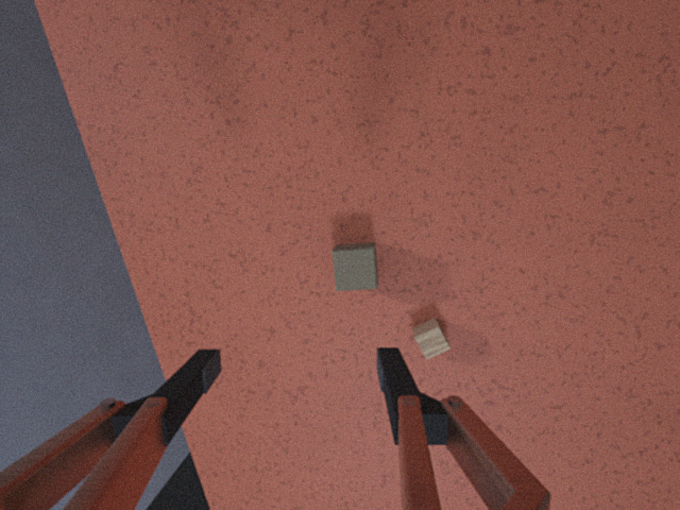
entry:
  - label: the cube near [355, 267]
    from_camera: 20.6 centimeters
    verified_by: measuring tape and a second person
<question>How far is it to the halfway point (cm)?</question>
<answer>10.3</answer>
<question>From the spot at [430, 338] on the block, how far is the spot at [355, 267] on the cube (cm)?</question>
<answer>6.2</answer>
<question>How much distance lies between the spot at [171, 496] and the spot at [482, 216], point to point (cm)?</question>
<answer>120.3</answer>
